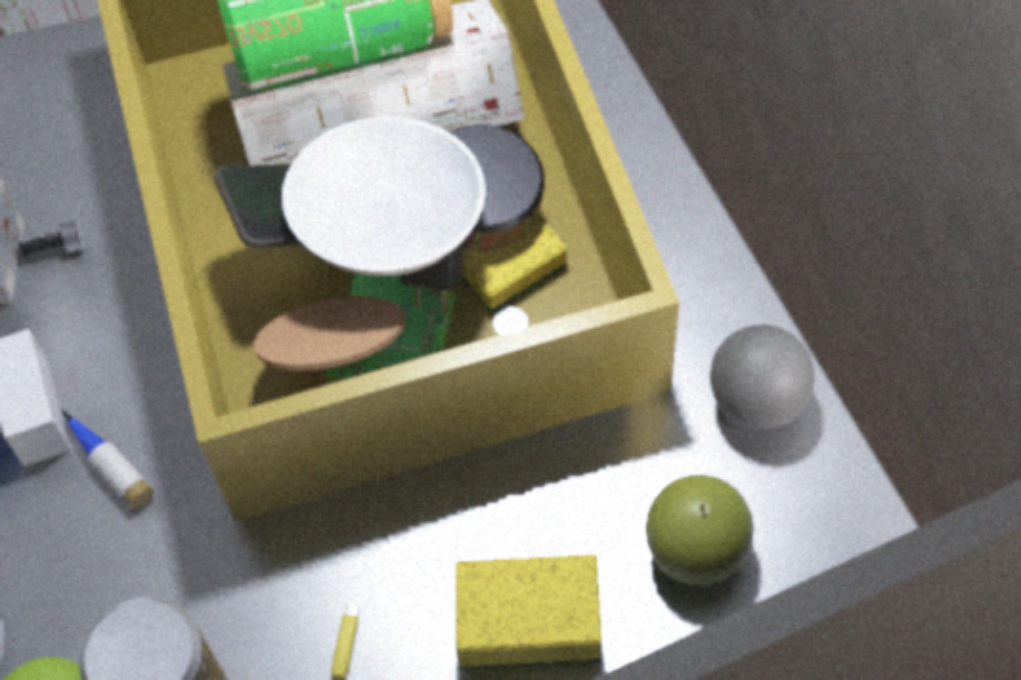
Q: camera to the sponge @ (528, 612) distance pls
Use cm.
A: Around 102 centimeters
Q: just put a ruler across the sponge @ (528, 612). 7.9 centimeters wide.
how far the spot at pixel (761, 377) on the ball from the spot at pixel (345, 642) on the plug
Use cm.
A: Around 28.1 centimeters
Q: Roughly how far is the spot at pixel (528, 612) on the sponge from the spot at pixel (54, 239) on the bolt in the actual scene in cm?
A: Around 40.2 centimeters
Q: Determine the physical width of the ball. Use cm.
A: Around 6.1 centimeters
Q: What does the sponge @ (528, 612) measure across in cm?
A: 7.9 centimeters
